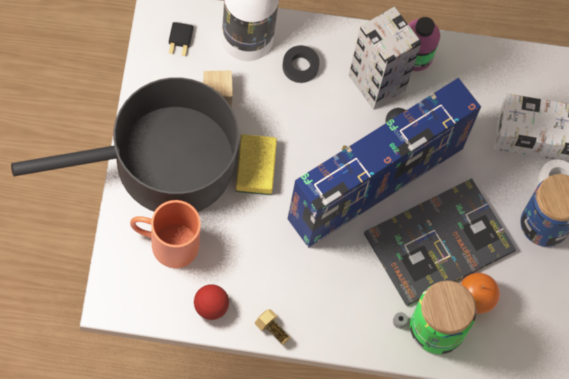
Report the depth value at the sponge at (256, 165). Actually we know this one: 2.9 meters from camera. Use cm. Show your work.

Depth ≈ 290.0 cm, as given
There's nothing to calculate: the depth is 290.0 cm.
